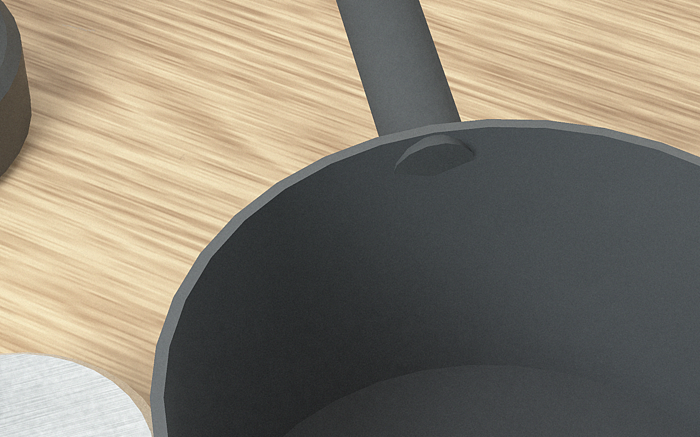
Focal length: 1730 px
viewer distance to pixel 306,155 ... 57 centimeters.
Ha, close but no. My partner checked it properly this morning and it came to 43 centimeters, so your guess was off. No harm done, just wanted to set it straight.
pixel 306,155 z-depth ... 43 centimeters.
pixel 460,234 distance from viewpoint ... 35 centimeters.
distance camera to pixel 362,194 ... 33 centimeters.
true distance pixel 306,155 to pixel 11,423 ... 12 centimeters.
